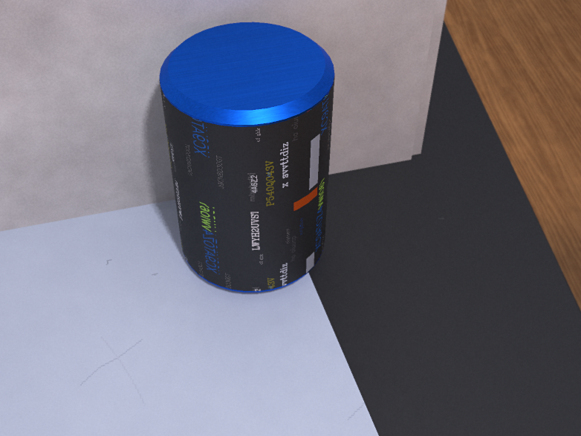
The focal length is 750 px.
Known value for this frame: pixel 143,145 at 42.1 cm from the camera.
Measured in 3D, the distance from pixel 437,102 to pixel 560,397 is 23.6 cm.
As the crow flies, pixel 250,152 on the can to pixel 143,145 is 11.2 cm.
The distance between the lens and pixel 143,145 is 42.1 cm.
